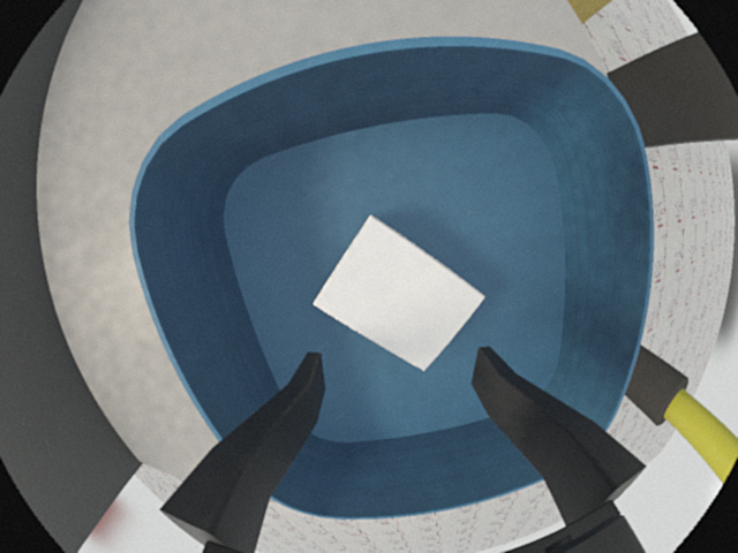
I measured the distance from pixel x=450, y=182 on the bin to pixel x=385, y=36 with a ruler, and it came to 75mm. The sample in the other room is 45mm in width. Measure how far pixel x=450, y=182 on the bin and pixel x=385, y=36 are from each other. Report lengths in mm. 75mm
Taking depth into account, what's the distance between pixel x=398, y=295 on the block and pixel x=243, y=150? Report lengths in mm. about 75mm
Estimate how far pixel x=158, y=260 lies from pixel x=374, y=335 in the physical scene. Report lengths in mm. about 76mm
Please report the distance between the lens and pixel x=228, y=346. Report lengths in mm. about 88mm
